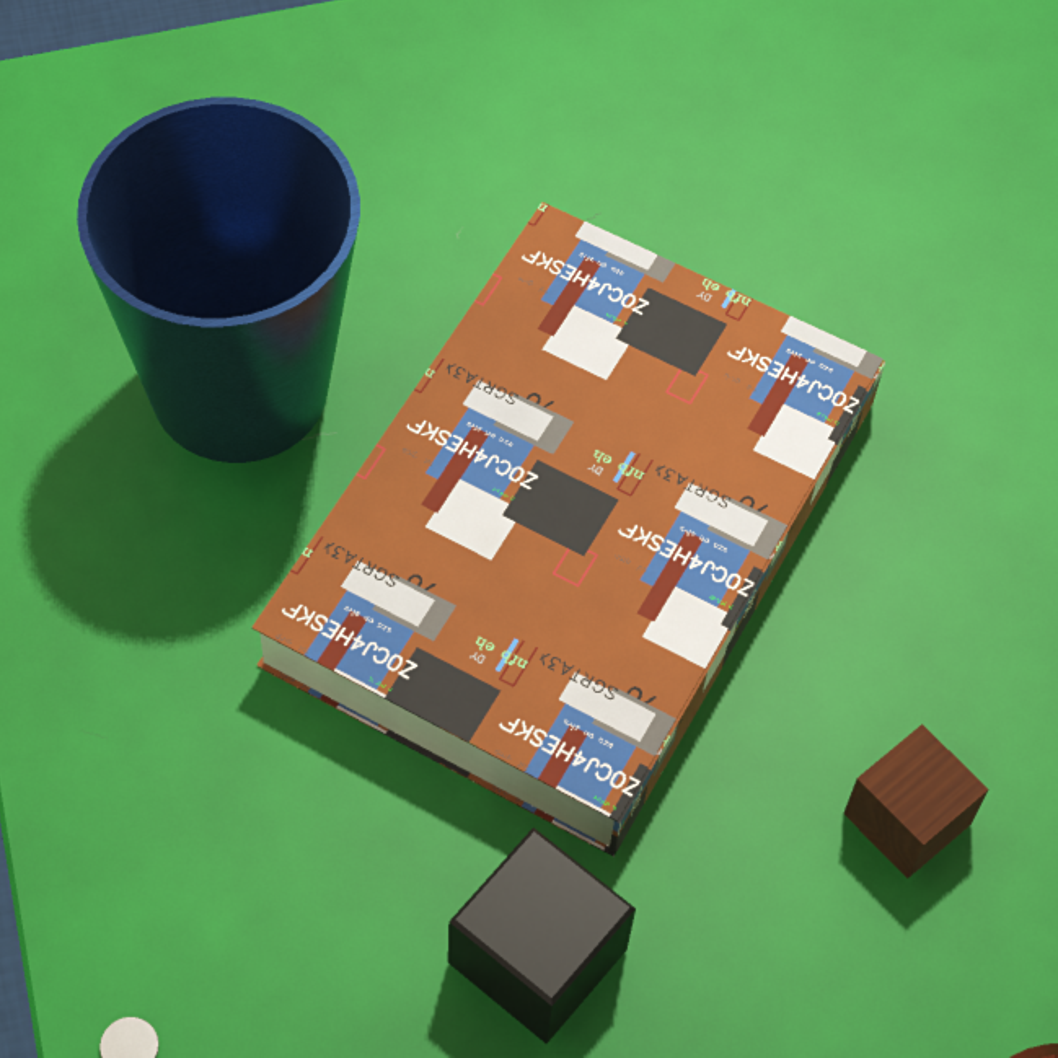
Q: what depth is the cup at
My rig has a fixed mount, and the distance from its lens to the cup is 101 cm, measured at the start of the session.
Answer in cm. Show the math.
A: Depth: about 101.0 cm (your figure)
No estimate is needed, so the answer is 101.0 cm.
